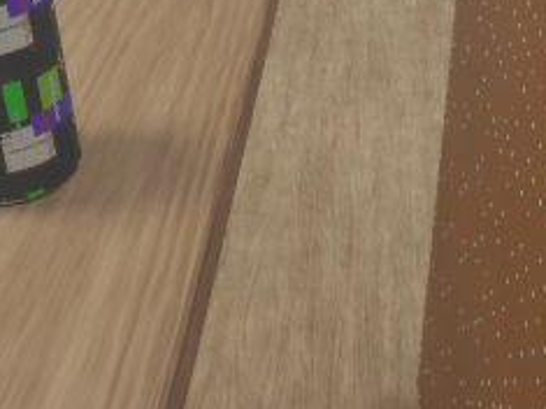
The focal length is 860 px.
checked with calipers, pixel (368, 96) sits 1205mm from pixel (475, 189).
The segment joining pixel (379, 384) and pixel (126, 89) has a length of 788mm.
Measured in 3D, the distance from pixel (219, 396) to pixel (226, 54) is 732mm.
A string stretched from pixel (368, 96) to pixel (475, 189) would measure 1205mm.
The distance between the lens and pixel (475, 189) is 691mm.
